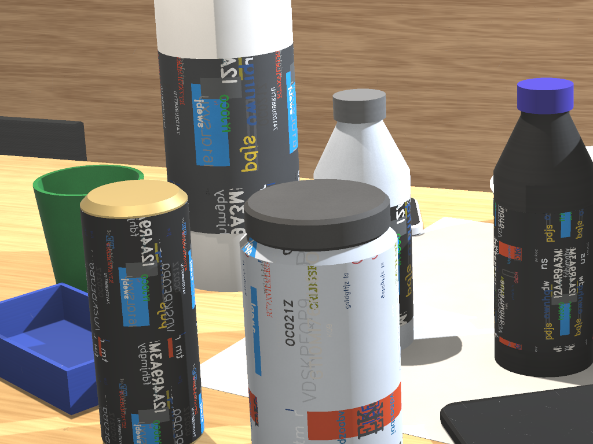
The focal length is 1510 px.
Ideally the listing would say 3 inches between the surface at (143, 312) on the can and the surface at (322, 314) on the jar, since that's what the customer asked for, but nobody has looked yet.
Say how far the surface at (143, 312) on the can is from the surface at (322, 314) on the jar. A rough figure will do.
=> 4 inches
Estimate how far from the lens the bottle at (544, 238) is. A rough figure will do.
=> 32 inches
